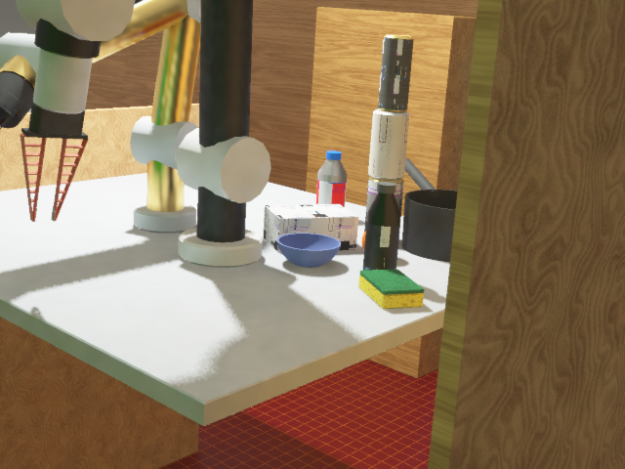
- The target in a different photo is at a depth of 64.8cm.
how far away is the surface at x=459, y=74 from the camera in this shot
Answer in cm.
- 281.1cm.
